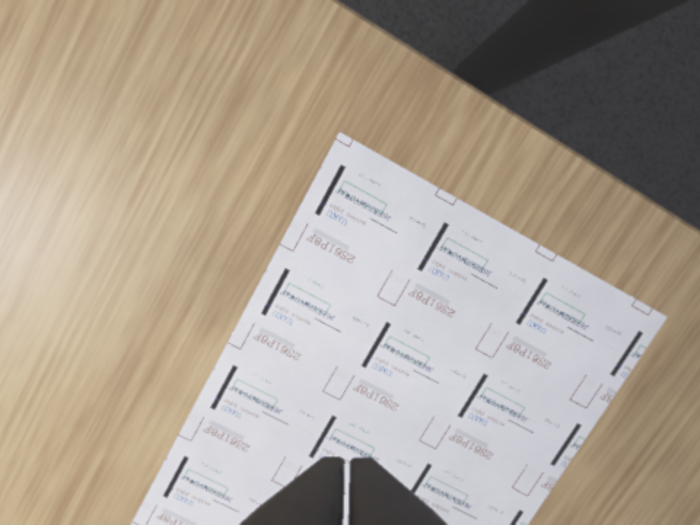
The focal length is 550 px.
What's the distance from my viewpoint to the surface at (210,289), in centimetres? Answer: 30.8
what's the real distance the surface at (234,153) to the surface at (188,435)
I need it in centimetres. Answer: 16.4
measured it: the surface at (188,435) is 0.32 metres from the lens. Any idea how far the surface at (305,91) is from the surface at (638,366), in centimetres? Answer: 23.9
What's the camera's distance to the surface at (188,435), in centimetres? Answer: 32
